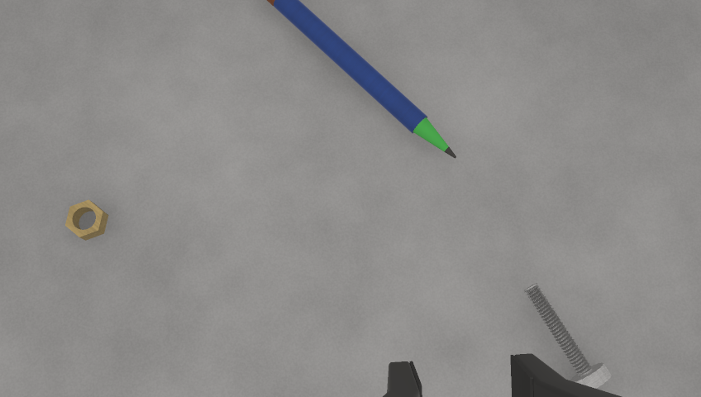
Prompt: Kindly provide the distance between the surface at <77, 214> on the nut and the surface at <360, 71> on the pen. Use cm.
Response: Roughly 12.4 cm.

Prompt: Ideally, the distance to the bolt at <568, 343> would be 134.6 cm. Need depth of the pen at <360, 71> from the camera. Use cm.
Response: Close to 26.9 cm.

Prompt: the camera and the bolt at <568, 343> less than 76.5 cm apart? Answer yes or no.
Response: Yes

